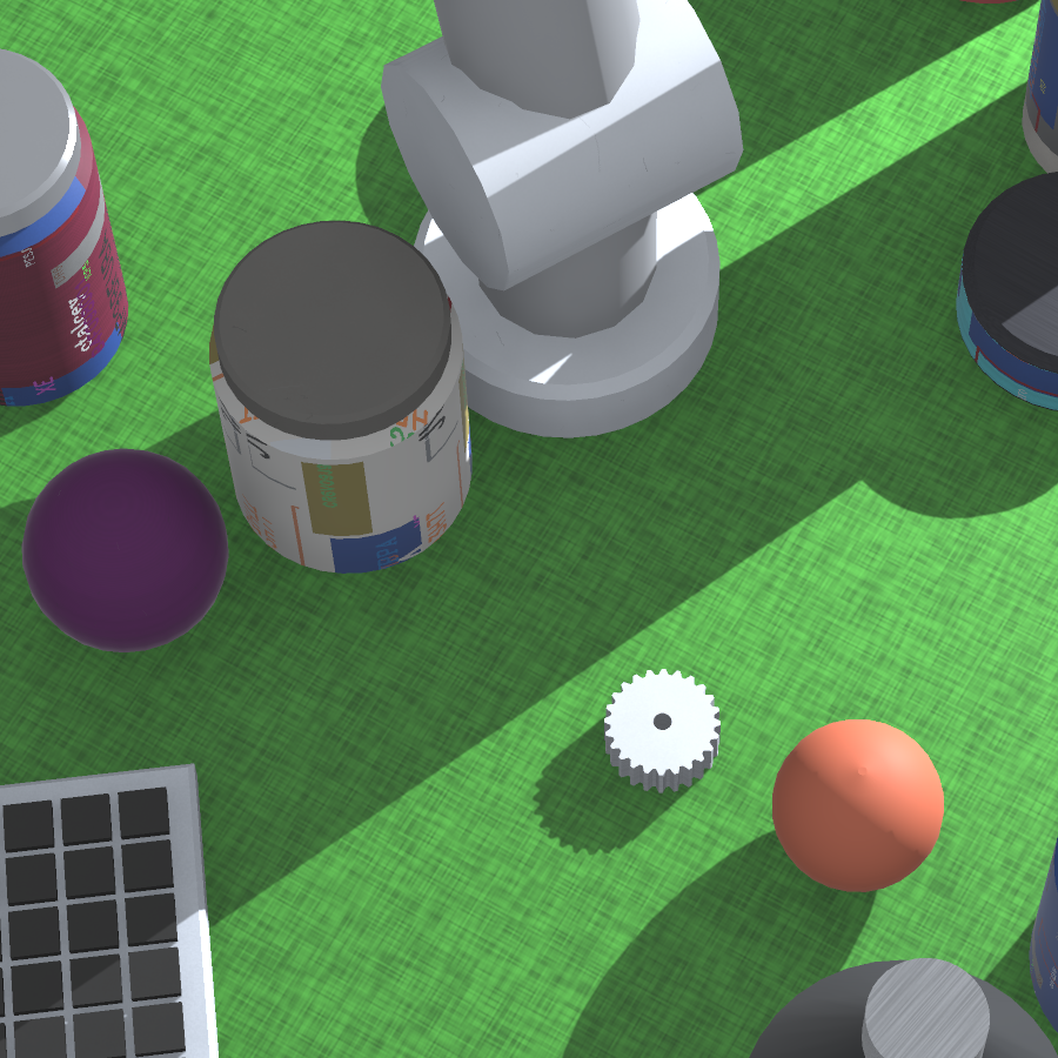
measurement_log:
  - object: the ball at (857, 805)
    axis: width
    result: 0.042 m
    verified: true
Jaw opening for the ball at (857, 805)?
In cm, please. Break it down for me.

Real span = 4.2 cm (given)
Answer: 4.2 cm
